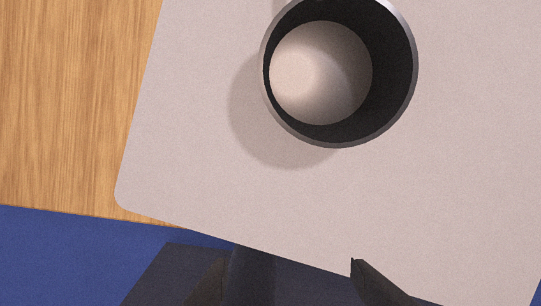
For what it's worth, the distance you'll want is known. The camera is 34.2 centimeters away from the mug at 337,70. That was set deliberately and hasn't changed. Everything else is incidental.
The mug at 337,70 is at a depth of 34.2 centimeters.
